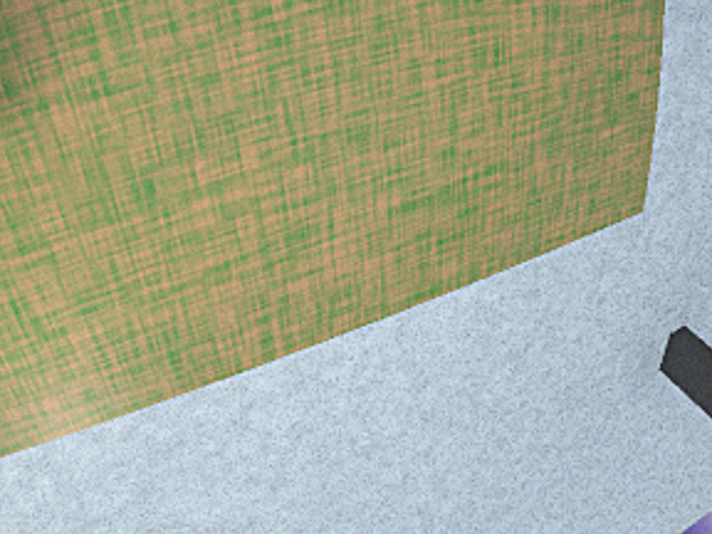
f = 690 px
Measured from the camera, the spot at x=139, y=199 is 38.2 centimeters away.
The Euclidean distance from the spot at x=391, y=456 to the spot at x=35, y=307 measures 202.6 centimeters.
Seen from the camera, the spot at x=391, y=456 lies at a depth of 228.6 centimeters.
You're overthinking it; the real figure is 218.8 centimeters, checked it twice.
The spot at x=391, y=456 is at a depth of 218.8 centimeters.
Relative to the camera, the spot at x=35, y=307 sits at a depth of 36.5 centimeters.
